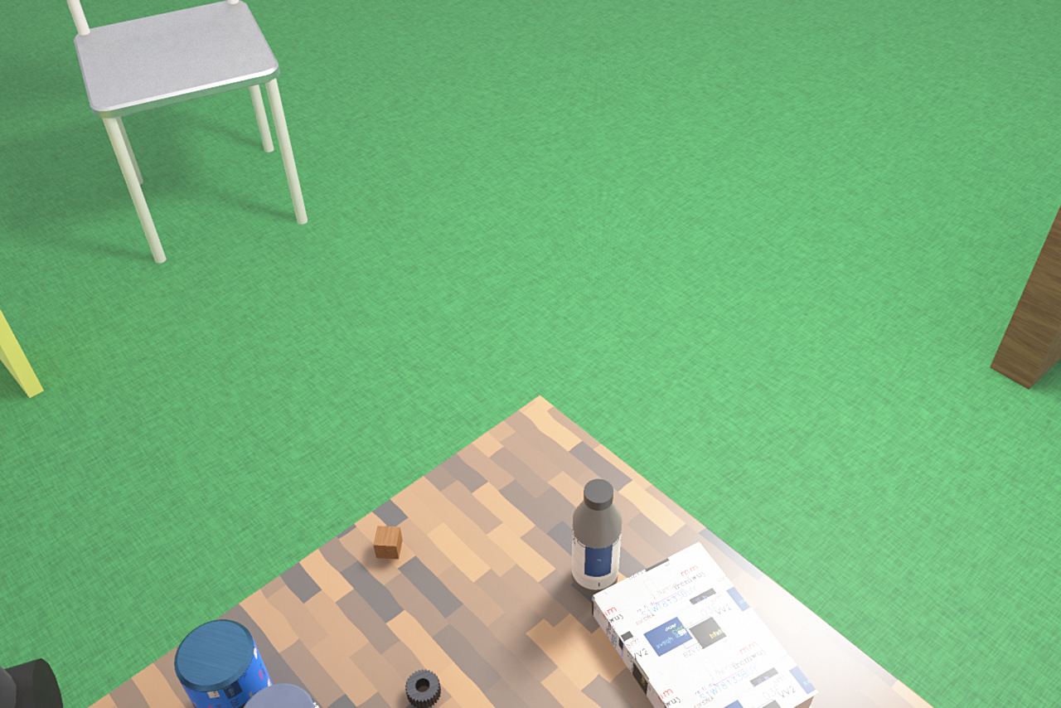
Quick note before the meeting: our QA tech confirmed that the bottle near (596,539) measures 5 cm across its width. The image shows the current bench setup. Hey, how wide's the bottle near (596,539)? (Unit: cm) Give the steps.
Physical size: about 5.0 cm (your figure)
No estimate is needed, so the answer is 5.0 cm.
